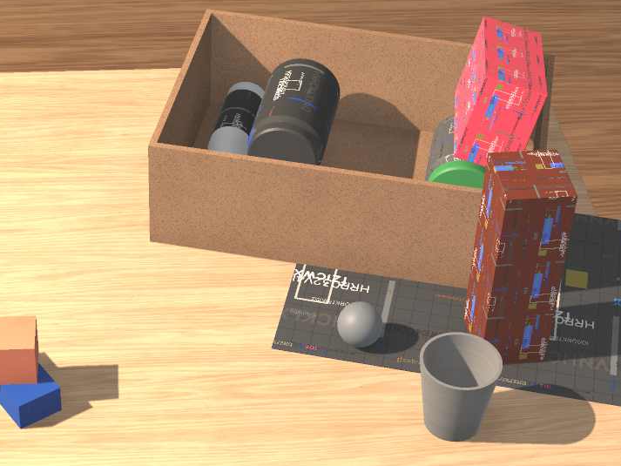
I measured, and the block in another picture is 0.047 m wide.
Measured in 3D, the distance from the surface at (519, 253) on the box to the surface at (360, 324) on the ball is 0.17 m.
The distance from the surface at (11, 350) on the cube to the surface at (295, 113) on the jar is 0.4 m.
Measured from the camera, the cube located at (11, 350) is 1.37 m away.
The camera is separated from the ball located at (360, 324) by 1.47 m.
